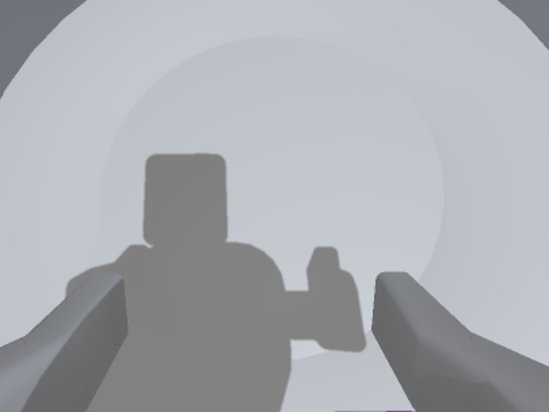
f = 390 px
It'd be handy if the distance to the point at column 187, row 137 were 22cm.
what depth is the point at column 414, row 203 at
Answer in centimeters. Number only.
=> 15.8
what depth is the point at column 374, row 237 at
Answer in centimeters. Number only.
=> 15.5
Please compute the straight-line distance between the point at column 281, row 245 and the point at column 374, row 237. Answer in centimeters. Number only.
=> 3.7
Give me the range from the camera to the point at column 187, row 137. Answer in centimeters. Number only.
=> 17.3
